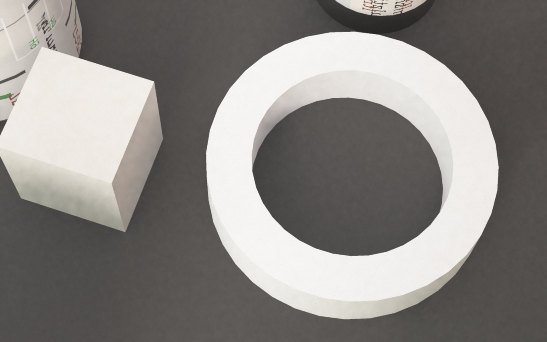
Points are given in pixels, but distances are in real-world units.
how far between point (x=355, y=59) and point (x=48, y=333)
6.2 inches.
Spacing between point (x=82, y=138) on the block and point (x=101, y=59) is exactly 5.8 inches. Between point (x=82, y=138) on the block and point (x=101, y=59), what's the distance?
5.8 inches.
